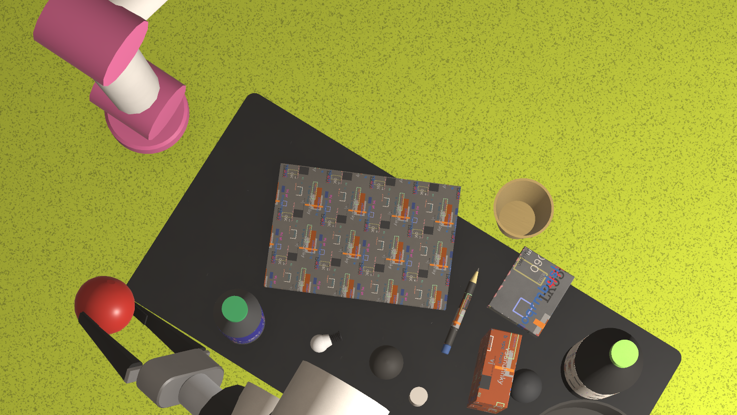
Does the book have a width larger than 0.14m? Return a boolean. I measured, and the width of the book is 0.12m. False
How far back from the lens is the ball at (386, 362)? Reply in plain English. 1.82m.
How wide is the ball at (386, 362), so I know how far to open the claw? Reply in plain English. 0.03m wide.
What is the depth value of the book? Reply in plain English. That's 1.86m.
